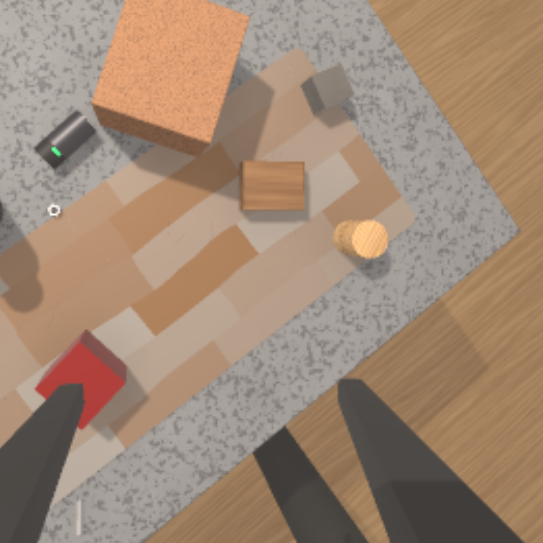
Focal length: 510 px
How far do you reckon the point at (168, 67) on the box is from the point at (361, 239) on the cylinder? 22.3 cm.
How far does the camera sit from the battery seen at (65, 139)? 41.4 cm.
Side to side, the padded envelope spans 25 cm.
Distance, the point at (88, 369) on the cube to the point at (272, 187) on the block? 22.2 cm.
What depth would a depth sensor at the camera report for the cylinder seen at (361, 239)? 46.9 cm.
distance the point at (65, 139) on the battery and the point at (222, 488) 117.1 cm.
